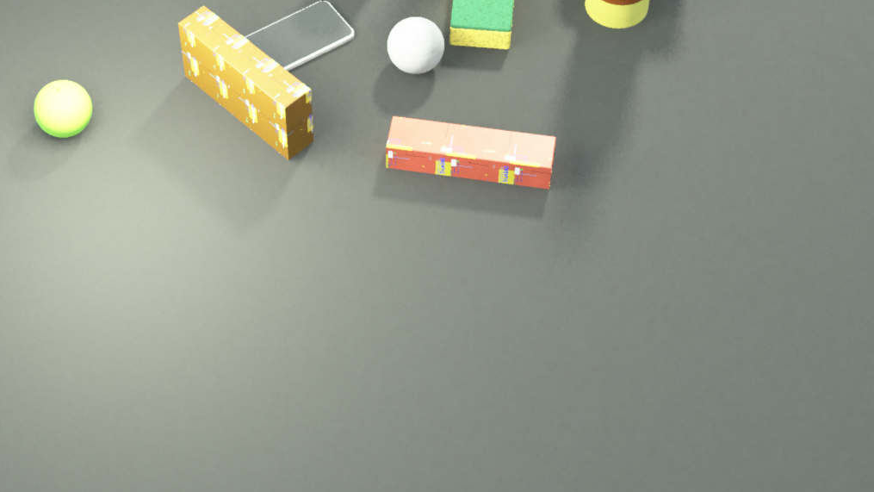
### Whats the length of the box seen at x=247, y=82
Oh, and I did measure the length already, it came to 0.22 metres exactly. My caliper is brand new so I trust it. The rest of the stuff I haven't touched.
0.22 metres.

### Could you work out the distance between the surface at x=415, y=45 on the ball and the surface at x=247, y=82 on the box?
0.23 metres.

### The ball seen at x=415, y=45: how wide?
0.07 metres.

